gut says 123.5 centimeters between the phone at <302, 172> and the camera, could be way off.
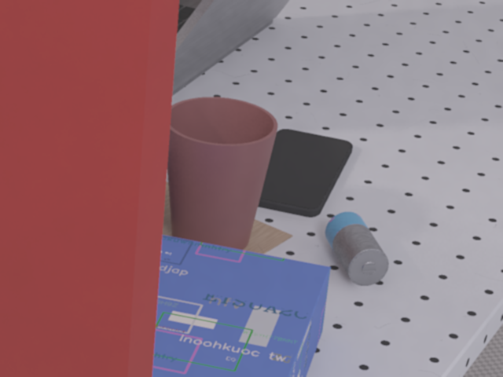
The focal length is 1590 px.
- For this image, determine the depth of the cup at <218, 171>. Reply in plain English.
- 119.6 centimeters from the camera.
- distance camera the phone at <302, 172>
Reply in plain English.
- It's 137.1 centimeters away.
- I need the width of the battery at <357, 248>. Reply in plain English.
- I'd estimate 3.2 centimeters.
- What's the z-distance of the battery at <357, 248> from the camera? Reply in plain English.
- Roughly 121.4 centimeters.
